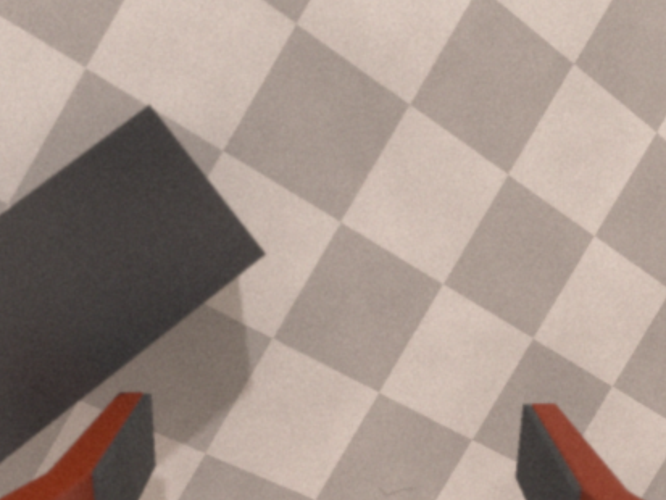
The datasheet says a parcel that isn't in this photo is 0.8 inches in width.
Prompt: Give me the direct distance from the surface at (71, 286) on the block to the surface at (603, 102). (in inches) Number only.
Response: 6

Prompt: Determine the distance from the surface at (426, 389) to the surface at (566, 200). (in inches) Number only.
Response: 2.7

